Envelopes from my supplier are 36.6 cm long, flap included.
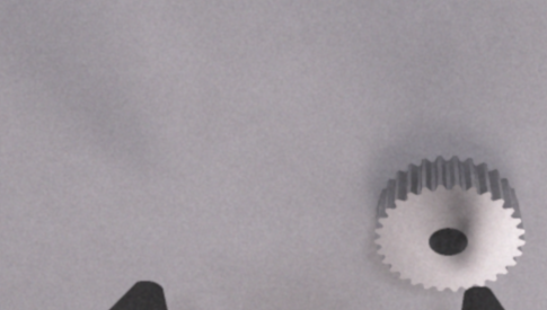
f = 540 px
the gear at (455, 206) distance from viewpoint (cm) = 12.4
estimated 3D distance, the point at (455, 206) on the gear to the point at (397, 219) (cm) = 1.4
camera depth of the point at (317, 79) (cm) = 12.6
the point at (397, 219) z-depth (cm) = 13.1
